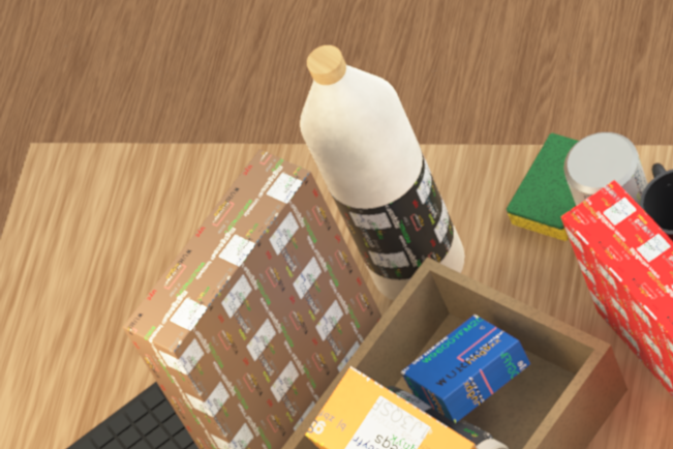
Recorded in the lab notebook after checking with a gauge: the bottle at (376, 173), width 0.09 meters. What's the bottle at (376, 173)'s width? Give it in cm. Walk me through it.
Real span: about 9.0 cm (from the question)
There's nothing to calculate: the width is 9.0 cm.
